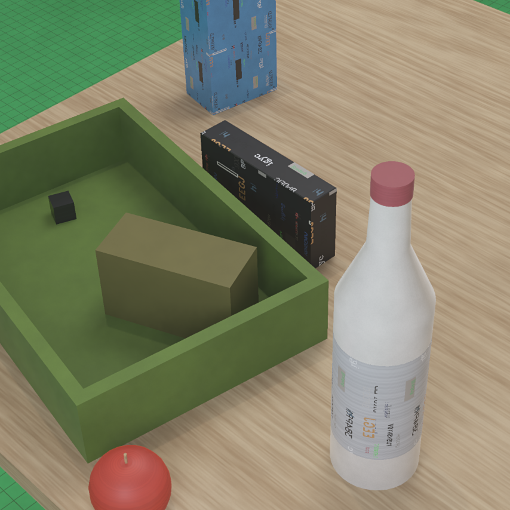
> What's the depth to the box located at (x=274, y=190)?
113.9 cm
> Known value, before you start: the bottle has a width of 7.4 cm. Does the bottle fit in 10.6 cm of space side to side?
yep
